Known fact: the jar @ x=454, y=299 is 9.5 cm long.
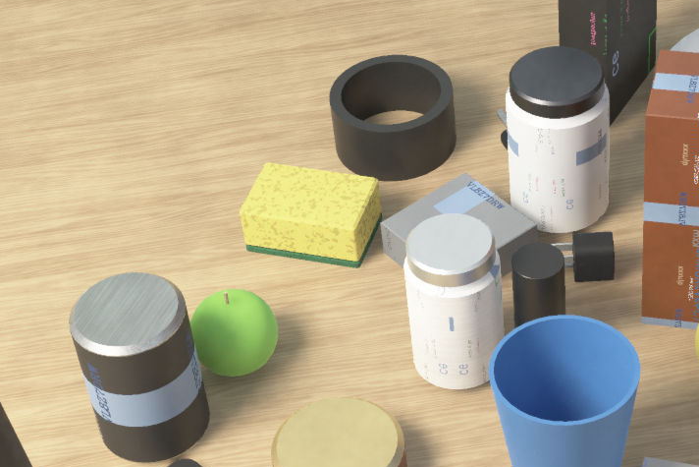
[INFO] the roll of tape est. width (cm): 7.2
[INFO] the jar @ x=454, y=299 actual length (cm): 9.5
